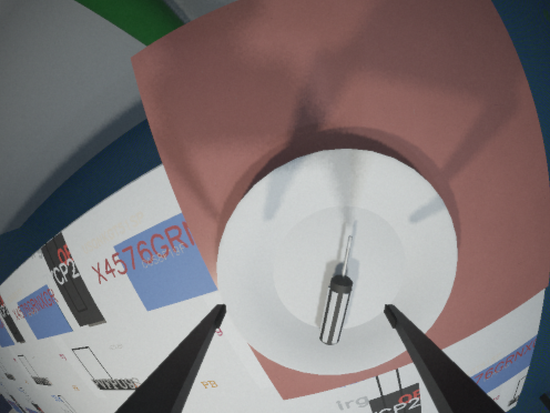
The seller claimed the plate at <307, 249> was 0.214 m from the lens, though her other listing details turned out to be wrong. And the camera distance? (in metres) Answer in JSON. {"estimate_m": 0.217}
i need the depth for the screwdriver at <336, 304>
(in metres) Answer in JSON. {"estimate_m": 0.2}
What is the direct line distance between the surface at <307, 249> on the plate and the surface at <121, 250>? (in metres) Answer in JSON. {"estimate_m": 0.194}
